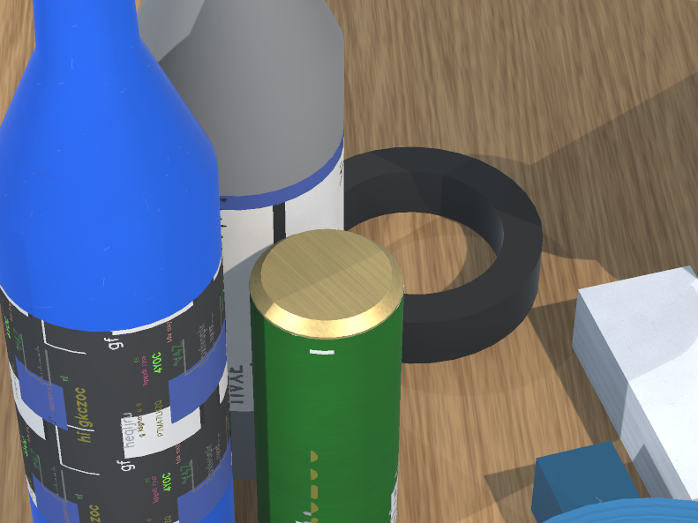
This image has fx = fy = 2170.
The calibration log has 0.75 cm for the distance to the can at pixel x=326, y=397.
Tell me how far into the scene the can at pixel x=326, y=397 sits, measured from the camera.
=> About 0.747 meters, going by the photo. Is 0.75 cm a typo?
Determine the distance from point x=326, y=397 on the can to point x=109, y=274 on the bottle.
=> ~0.102 meters.
